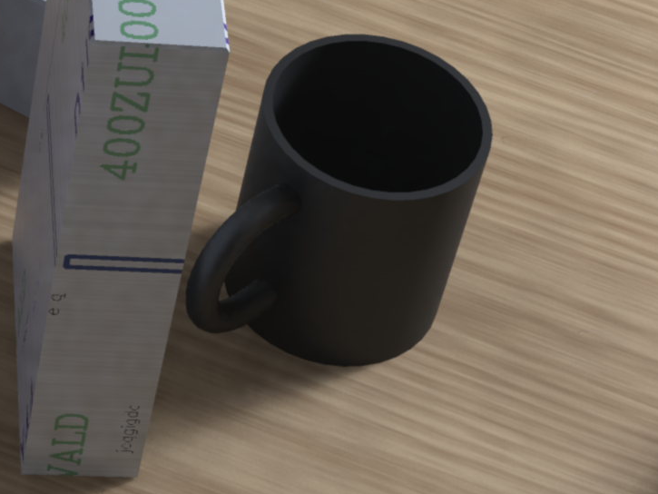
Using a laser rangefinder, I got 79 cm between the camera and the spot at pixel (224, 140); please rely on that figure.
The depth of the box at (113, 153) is 60 cm.
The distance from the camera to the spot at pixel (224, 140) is 79 cm.
